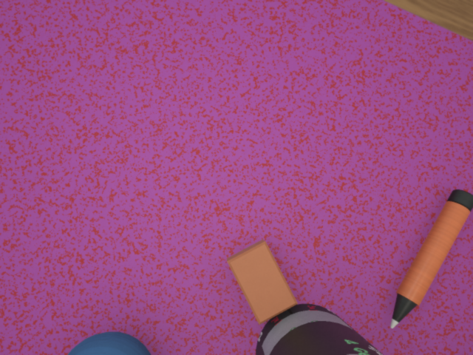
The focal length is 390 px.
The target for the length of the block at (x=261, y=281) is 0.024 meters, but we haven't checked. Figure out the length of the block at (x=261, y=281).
0.045 meters
